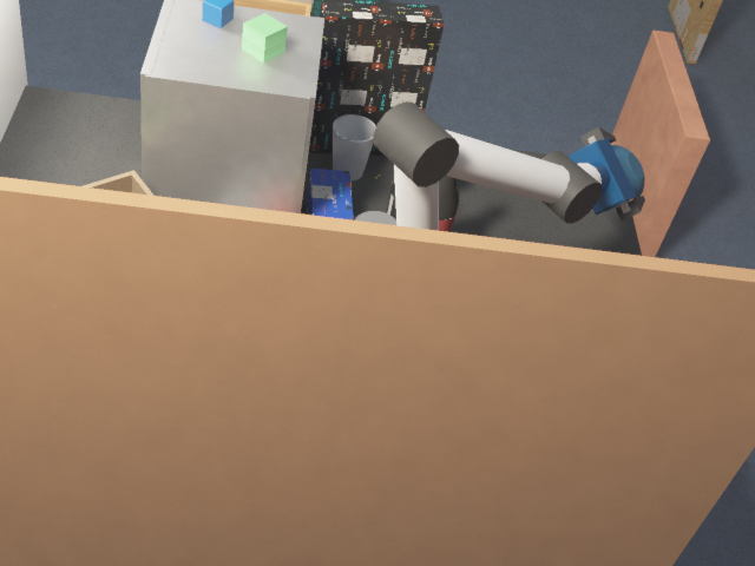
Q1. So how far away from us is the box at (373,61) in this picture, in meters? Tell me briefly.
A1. The box at (373,61) sits 1.73m from the camera.

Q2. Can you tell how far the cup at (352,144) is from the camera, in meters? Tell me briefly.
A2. Relative to the camera, the cup at (352,144) sits at a depth of 1.75m.

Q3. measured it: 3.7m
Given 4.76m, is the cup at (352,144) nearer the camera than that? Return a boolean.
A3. true

